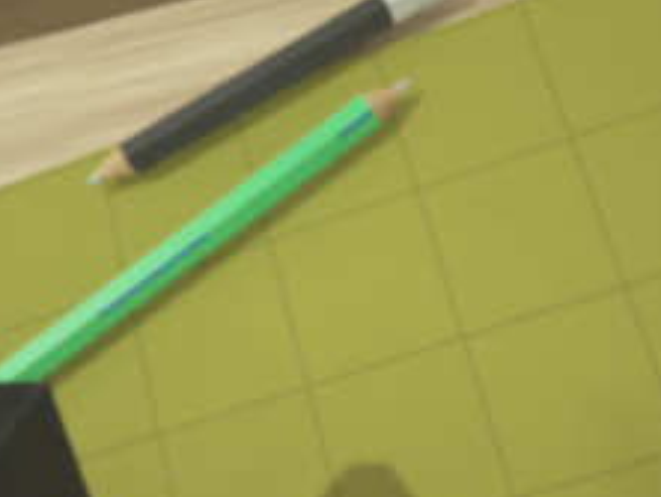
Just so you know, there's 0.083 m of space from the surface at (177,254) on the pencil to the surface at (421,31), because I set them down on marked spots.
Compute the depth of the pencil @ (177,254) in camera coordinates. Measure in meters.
Measured from the camera, the pencil @ (177,254) is 0.167 m away.
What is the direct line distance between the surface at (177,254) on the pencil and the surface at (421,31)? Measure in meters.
The straight-line distance between the surface at (177,254) on the pencil and the surface at (421,31) is 0.083 m.
